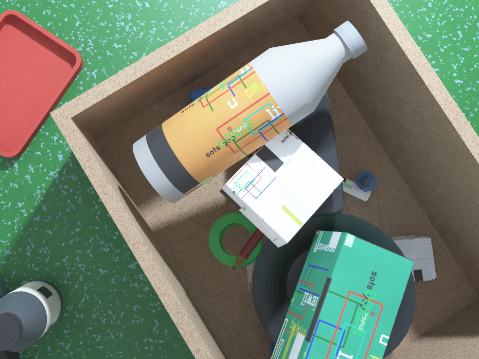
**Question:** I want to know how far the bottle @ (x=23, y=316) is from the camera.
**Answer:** 20 in

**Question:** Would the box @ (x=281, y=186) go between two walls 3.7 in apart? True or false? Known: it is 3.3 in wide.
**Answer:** True

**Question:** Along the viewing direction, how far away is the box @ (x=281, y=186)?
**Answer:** 19.3 in

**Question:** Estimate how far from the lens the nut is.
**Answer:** 24.6 in

